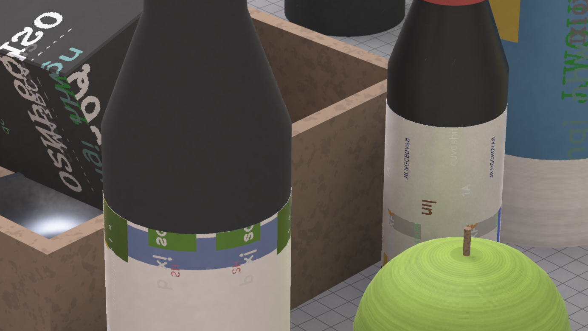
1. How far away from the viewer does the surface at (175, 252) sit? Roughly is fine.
~72 centimeters.
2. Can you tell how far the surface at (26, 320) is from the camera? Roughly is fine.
~81 centimeters.
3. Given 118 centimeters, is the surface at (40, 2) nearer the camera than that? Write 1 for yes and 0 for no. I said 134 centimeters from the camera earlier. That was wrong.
1
